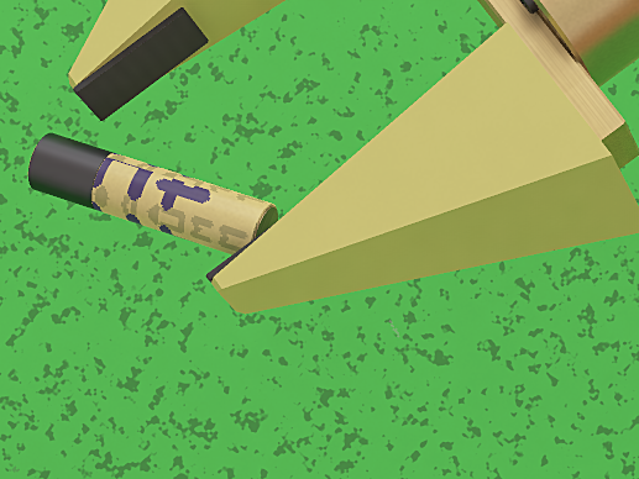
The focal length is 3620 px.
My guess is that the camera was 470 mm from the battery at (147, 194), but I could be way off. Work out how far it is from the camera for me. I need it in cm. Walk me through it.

Real size ~ 1.0 cm
Edge pixels: (142, 225), (161, 168)
Apparent size = sqrt((161 - 142)**2 + (225 - 168)**2) = 60 px
Distance from the camera = focal length * real size / apparent size = 3620 * 1.0 / 60 = 60.3 cm
